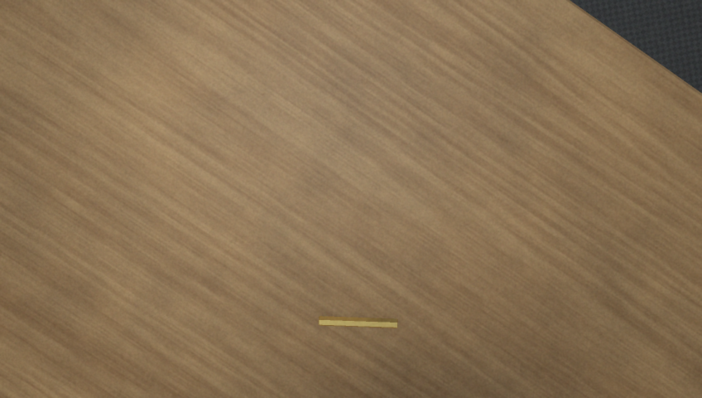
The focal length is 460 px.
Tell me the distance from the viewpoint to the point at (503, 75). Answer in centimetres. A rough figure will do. Roughly 19cm.
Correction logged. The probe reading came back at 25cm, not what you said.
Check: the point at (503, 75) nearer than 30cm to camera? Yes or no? yes
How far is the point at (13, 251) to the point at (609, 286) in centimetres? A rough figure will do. 34cm
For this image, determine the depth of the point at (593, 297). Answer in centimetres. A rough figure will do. It's 26cm away.
